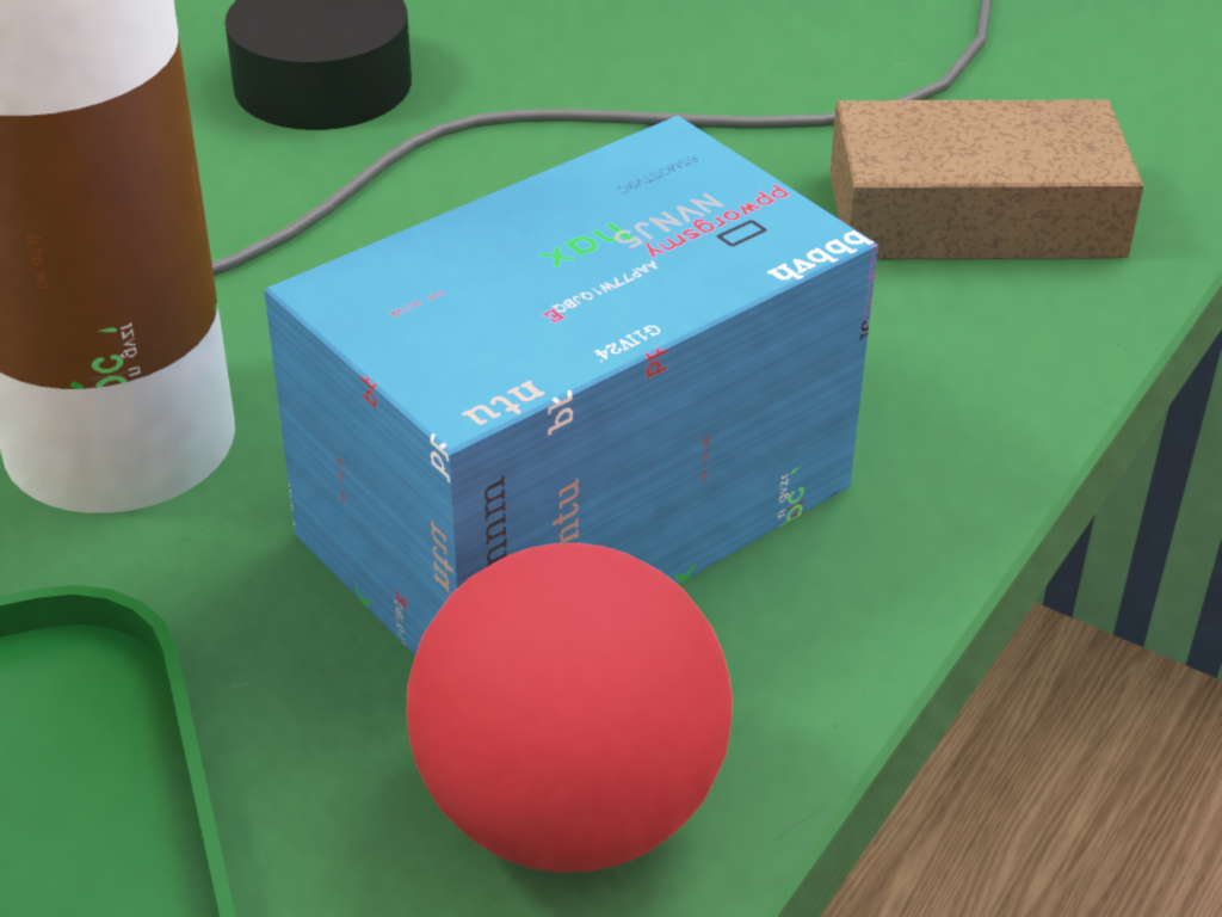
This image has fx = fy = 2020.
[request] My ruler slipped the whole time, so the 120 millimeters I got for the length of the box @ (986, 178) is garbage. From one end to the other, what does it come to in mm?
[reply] 90 millimeters.
